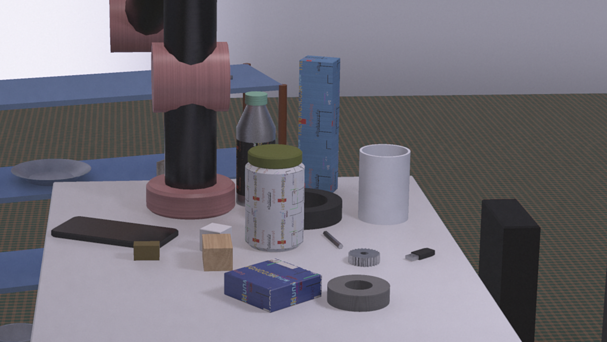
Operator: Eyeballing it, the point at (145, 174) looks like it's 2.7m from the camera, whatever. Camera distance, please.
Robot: 3.27m
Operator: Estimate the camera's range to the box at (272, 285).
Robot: 1.74m
